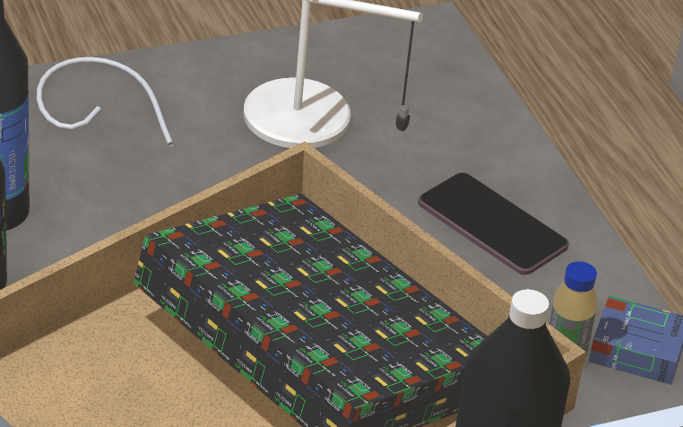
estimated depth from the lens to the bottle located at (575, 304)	2.2 m
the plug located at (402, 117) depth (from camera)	2.4 m
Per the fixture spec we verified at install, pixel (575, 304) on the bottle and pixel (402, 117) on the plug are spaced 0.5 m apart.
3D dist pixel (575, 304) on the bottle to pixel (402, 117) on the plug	0.5 m
